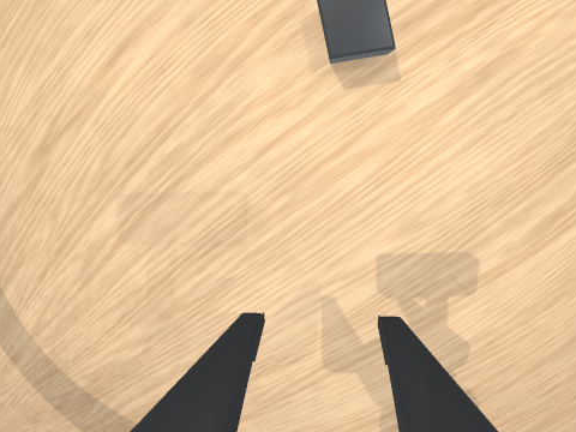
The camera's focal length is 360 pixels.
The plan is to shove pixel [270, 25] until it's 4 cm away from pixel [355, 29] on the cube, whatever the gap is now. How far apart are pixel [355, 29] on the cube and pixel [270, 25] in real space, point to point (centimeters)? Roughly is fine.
6 cm.

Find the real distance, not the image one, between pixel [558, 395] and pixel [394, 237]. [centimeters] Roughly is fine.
26 cm.

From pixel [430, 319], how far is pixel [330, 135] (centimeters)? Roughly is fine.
15 cm.

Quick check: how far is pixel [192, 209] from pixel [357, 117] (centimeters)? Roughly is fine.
12 cm.

